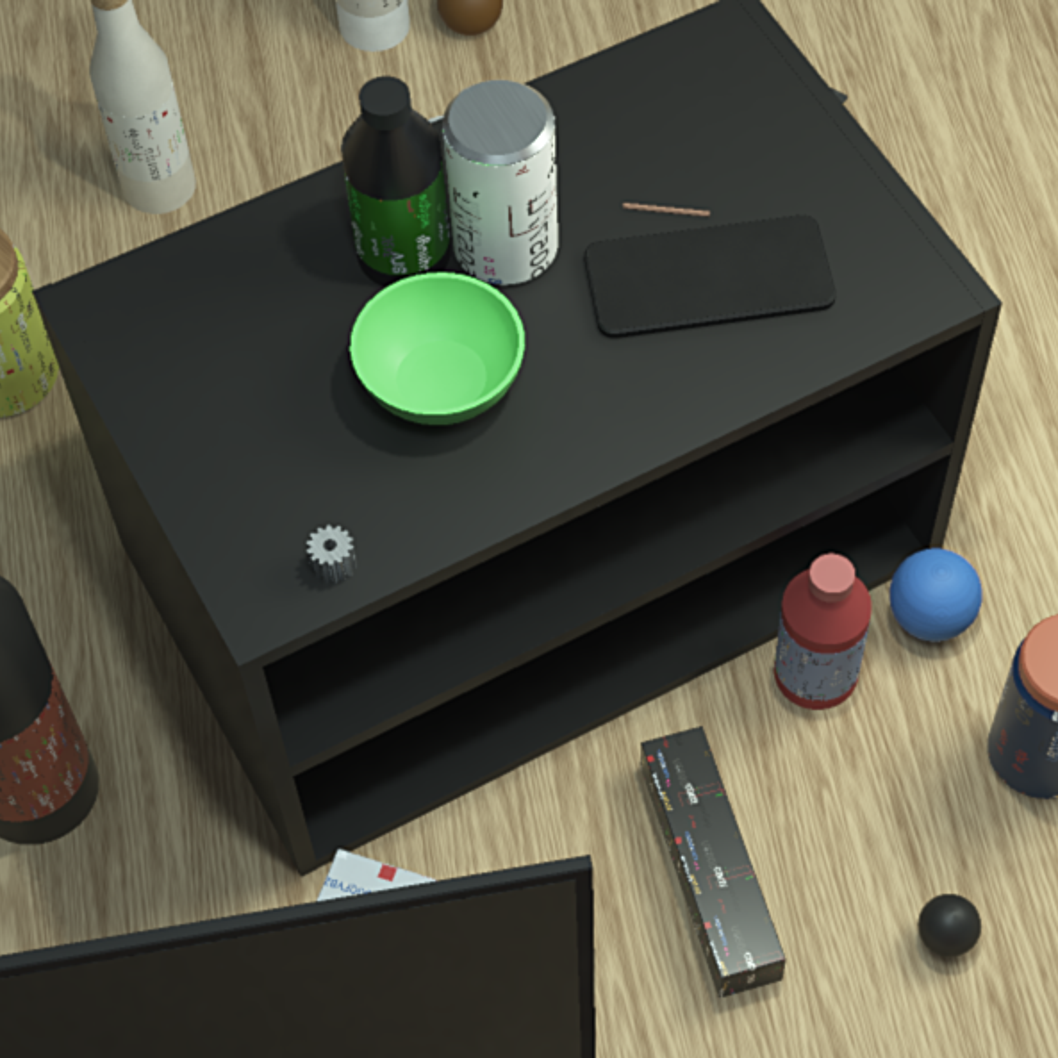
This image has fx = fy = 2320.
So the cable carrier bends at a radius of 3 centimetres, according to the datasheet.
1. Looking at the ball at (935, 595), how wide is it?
Roughly 6 centimetres.
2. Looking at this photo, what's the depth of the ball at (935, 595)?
Roughly 164 centimetres.
